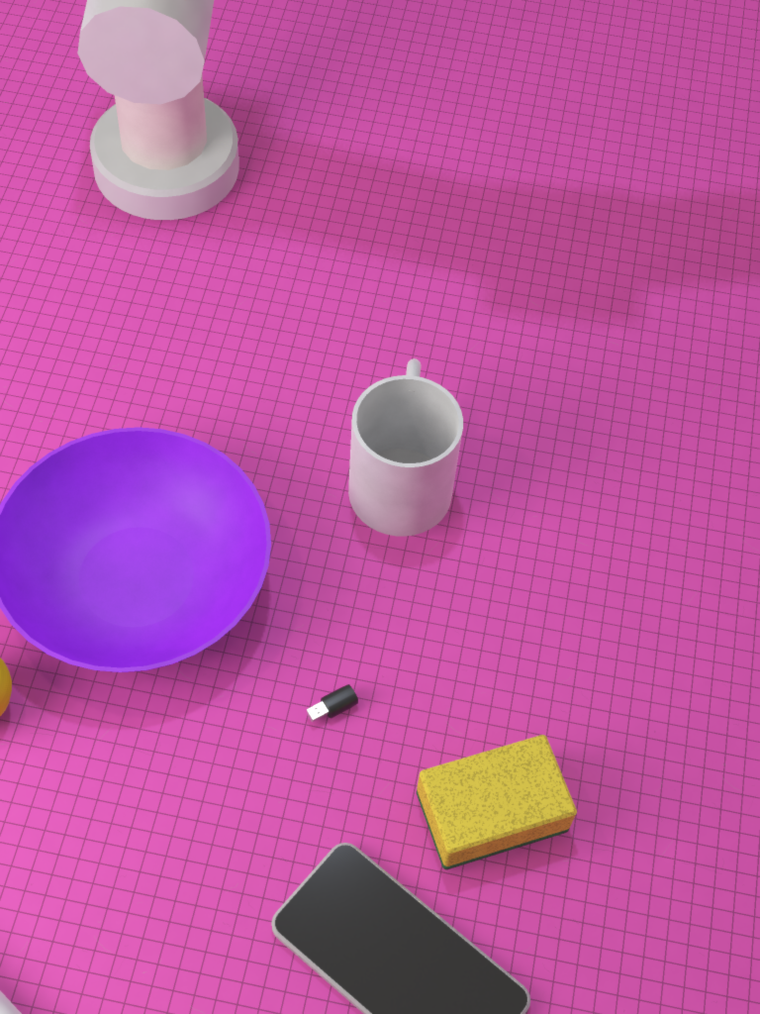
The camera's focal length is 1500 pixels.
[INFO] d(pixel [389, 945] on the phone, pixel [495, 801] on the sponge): 0.109 metres
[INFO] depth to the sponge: 0.936 metres
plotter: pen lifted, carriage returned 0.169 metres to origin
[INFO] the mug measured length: 0.124 metres
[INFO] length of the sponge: 0.091 metres
